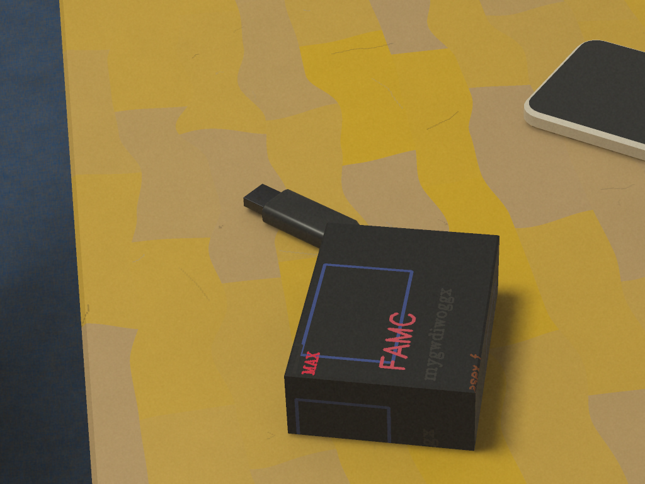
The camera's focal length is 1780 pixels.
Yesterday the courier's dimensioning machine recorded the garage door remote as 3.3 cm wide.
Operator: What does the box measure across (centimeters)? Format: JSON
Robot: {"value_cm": 6.8}
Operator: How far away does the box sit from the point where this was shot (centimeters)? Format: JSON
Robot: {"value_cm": 61}
